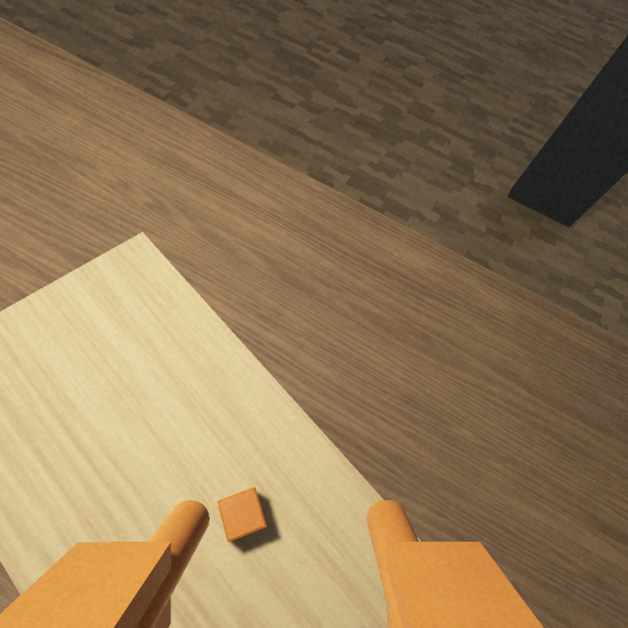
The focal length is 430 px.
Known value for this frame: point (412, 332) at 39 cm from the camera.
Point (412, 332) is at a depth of 39 cm.
